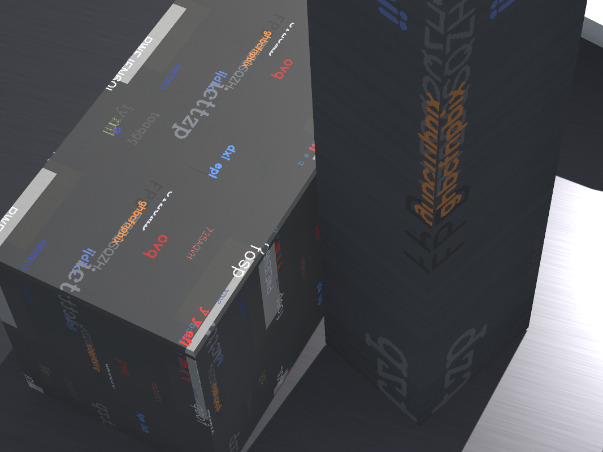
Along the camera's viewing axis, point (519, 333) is 40.8 centimetres out.
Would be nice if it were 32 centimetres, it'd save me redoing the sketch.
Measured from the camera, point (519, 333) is 40.8 centimetres away.
